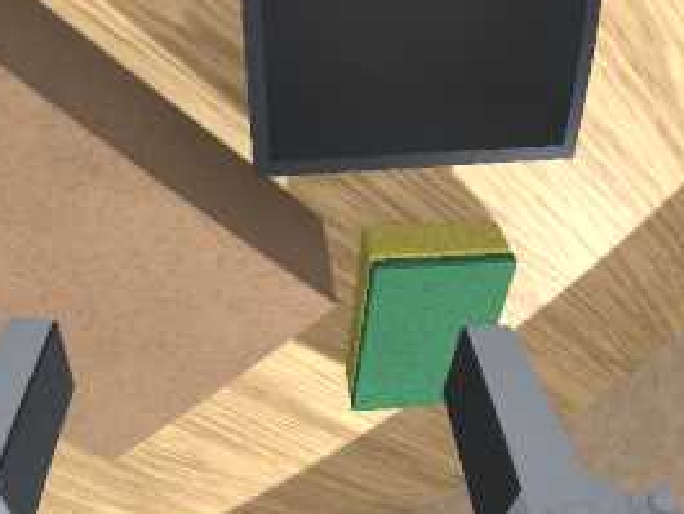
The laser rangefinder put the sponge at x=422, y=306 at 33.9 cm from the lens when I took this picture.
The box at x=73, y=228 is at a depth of 23.7 cm.
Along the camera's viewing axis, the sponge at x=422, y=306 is 33.9 cm out.
